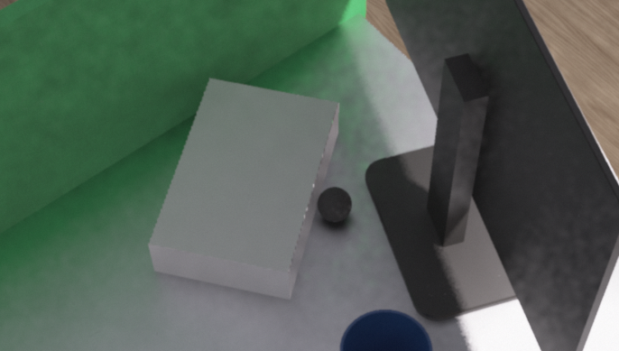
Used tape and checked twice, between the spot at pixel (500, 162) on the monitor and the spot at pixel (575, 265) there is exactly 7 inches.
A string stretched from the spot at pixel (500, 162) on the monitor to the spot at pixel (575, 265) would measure 7 inches.
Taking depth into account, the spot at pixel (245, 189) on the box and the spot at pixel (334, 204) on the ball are 4 inches apart.
